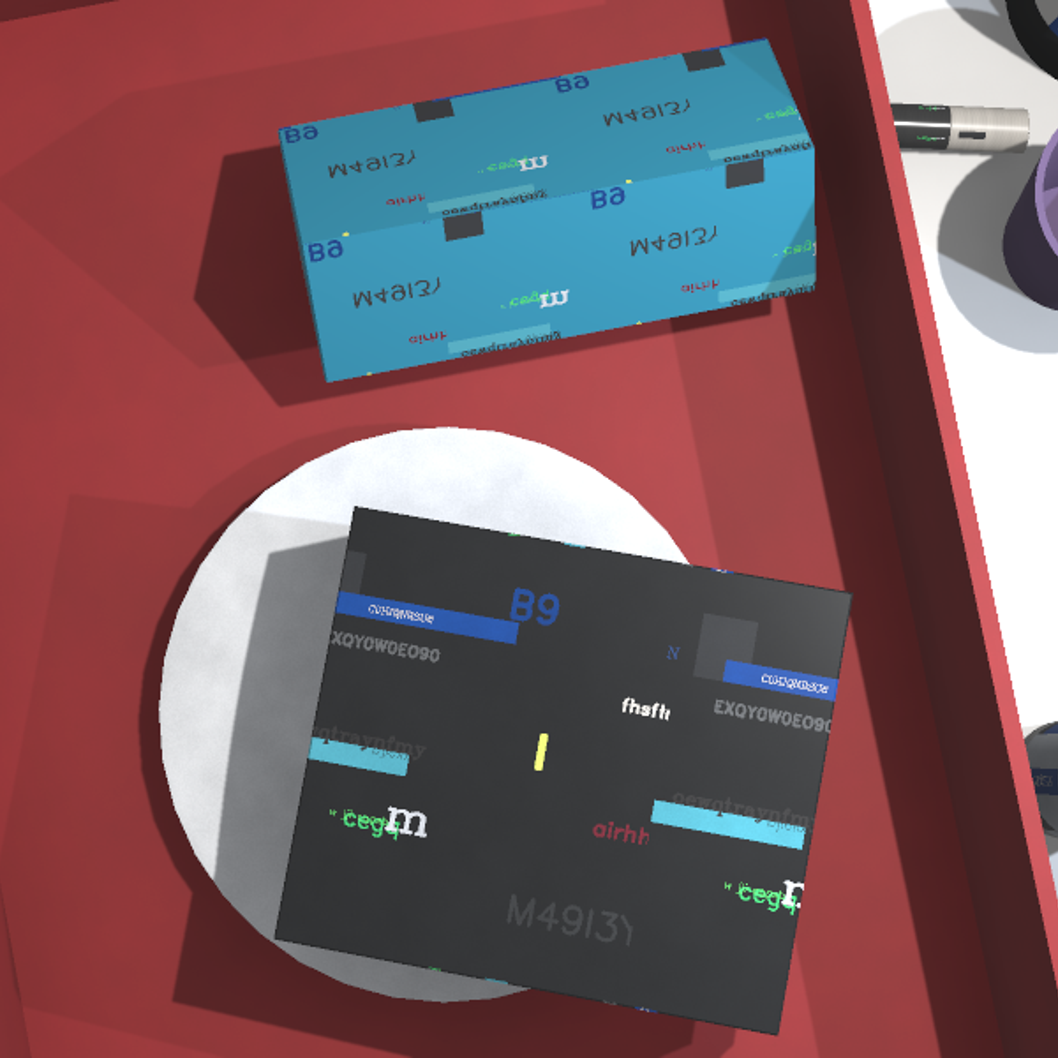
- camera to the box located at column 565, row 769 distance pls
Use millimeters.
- 1010 millimetres.
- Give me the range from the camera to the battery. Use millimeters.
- 1124 millimetres.
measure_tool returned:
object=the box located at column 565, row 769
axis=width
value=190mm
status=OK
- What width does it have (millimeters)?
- 190 millimetres.
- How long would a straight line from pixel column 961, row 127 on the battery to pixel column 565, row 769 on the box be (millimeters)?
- 330 millimetres.
